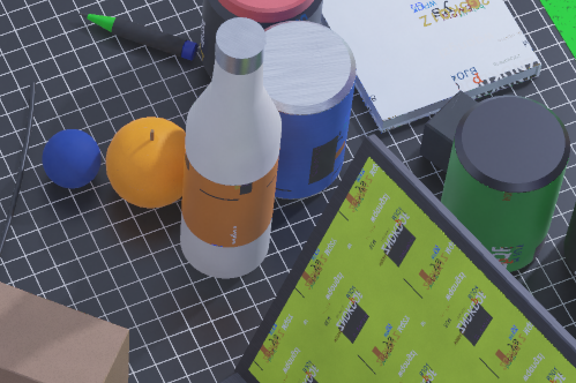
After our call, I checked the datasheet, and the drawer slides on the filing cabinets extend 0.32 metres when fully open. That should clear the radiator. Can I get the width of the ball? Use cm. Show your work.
Depth ~ 180.0 cm
Edge pixels: (43, 158), (101, 158)
Apparent size = 101 - 43 = 58 px
Focal length ~ 2690 px
Physical size = depth * apparent size / focal length = 180.0 * 58 / 2690 = 3.9 cm
